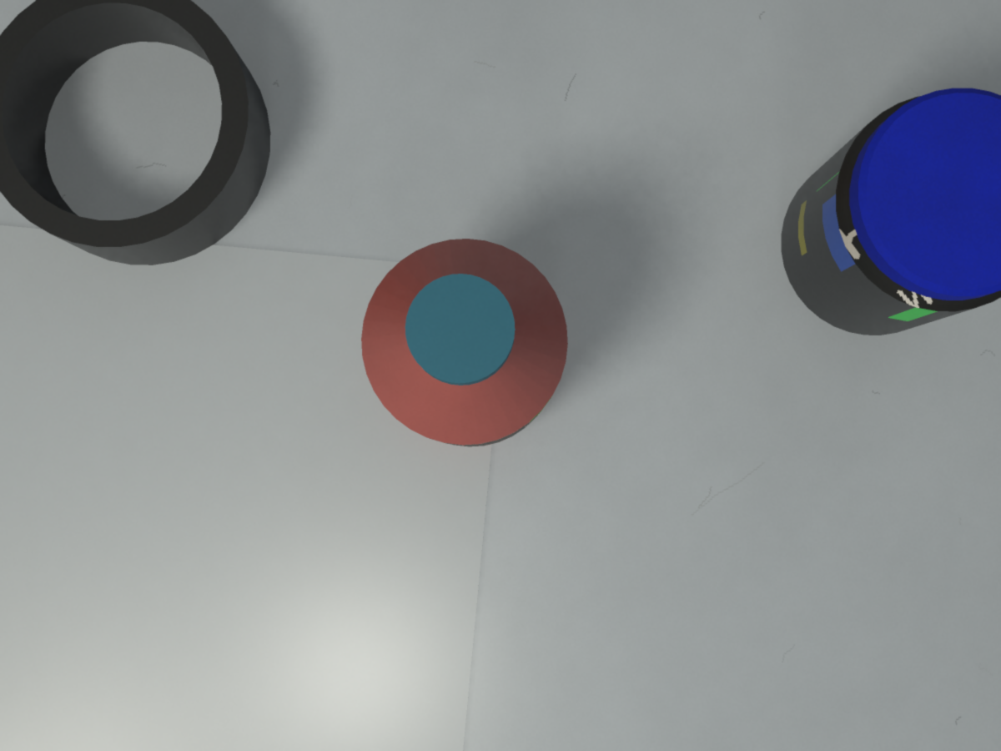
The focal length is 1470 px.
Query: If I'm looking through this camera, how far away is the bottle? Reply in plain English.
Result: 15.8in.
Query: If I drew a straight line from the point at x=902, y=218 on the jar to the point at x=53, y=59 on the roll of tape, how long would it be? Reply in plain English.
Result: About 12in, straight-line.
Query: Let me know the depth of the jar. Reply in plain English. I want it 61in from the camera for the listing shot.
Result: Roughly 17.2in.
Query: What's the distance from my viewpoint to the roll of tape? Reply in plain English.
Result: It's 21.1in away.
